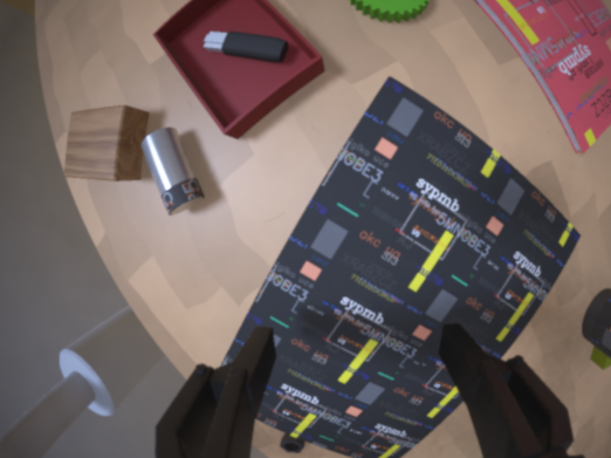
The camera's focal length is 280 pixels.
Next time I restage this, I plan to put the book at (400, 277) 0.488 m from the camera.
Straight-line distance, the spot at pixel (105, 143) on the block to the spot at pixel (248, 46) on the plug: 0.111 m.
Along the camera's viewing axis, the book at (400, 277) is 0.15 m out.
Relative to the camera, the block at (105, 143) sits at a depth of 0.153 m.
